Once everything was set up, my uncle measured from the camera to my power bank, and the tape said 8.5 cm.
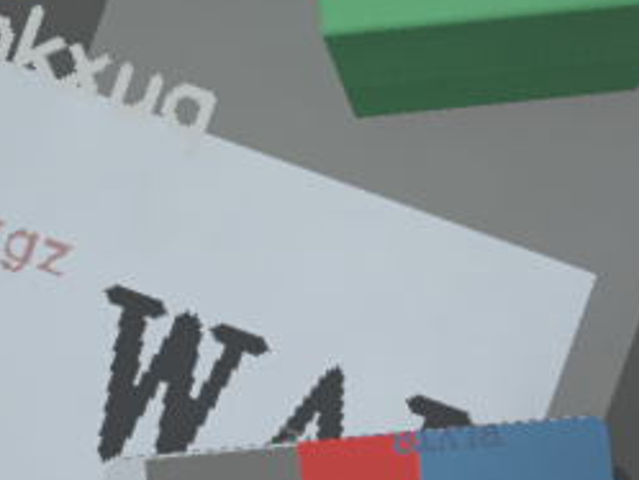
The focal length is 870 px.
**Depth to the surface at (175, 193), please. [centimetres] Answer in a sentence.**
Measured from the camera, the surface at (175, 193) is 15.4cm away.

